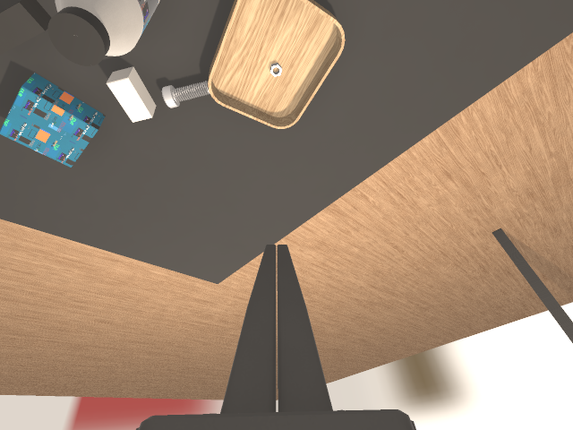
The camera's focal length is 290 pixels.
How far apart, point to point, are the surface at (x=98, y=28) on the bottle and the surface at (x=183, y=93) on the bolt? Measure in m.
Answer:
About 0.172 m.
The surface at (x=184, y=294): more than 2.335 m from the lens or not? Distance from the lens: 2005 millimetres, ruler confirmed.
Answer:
No.
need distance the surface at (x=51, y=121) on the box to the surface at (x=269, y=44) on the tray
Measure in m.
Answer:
About 0.269 m.
